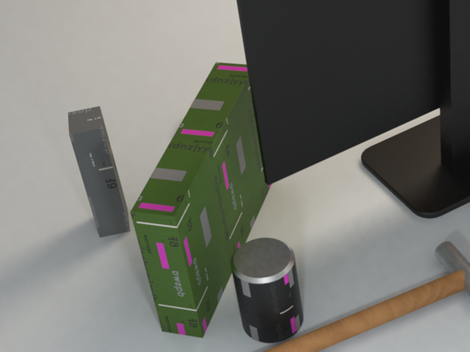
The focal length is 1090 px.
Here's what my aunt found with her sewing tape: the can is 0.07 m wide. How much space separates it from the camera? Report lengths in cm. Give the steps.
True span ≈ 7.0 cm (your figure)
Edges: (236, 295), (299, 286)
Apparent span = √((299 - 236)² + (295 - 286)²) = 64 px
Distance = focal length · true span / apparent span = 1090 · 7.0 / 64 = 119.2 cm
